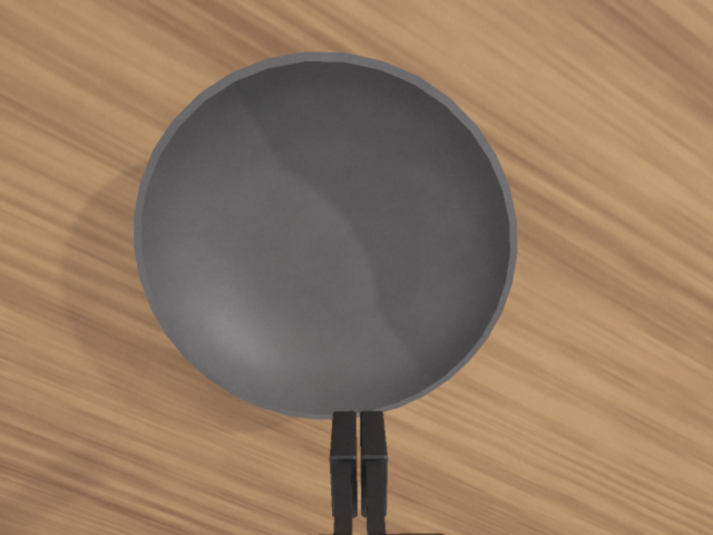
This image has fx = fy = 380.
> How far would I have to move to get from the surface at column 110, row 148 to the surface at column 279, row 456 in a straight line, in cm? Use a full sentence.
Going straight from the surface at column 110, row 148 to the surface at column 279, row 456 covers 20cm.
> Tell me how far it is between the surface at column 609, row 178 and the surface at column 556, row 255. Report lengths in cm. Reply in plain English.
Straight-line distance, the surface at column 609, row 178 to the surface at column 556, row 255: 4.4cm.
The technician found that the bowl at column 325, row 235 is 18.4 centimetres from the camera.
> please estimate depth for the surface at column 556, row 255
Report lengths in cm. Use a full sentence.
Along the camera's viewing axis, the surface at column 556, row 255 is 19.2cm out.
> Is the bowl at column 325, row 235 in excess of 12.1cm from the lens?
Yes
